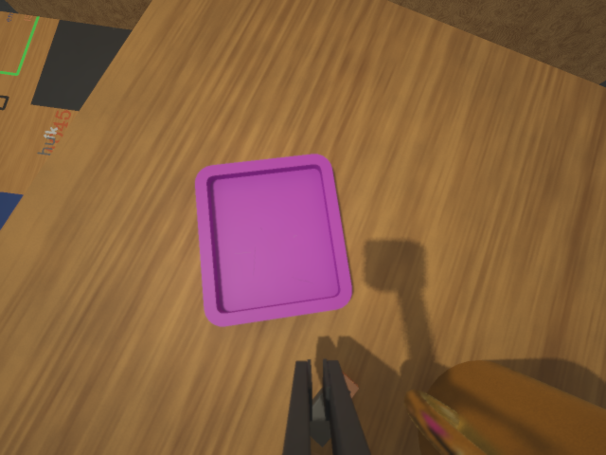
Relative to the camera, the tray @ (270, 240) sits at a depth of 169 mm.
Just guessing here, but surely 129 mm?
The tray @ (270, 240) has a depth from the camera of 169 mm.
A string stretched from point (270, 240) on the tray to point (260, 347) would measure 66 mm.
